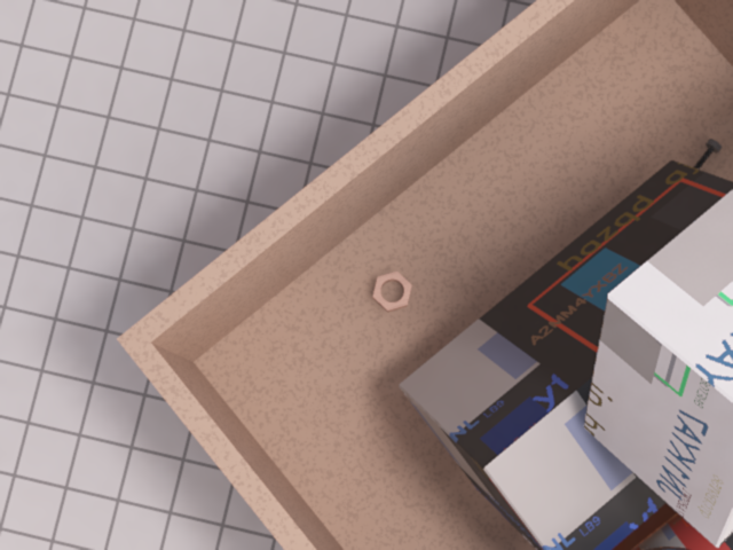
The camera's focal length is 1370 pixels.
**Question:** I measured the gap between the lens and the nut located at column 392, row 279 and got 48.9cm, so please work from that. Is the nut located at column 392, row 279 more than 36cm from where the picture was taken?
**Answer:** Yep

